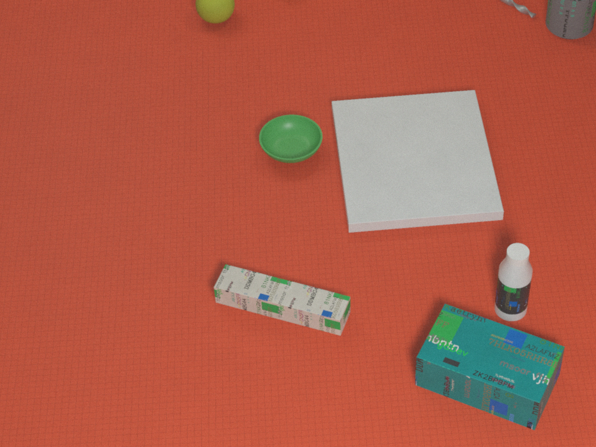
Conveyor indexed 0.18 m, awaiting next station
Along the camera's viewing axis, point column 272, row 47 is 2.3 m out.
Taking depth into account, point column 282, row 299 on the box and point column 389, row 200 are 0.25 m apart.
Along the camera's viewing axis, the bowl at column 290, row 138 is 2.16 m out.
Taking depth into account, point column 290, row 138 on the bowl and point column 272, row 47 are 0.22 m apart.
